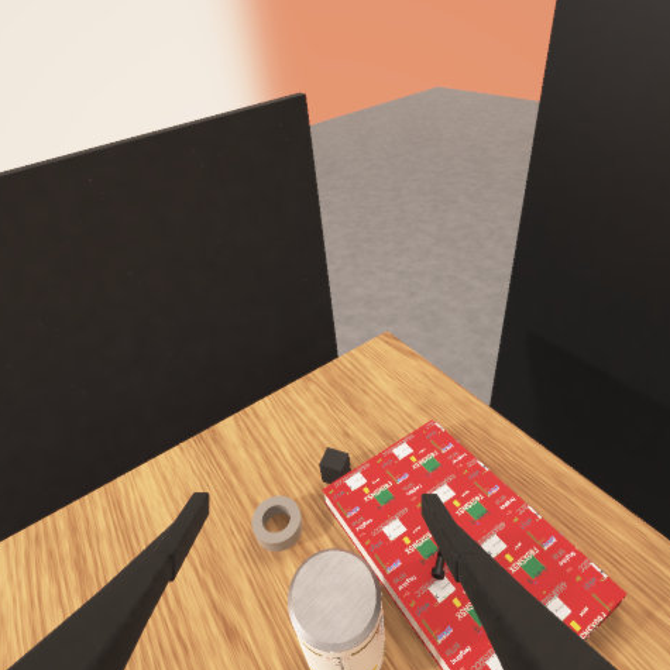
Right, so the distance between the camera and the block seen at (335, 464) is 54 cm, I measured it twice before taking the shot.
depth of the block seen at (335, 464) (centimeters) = 54
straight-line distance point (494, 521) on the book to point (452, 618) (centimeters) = 11
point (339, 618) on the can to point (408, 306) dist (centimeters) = 201
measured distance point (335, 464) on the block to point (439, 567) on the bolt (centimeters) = 15
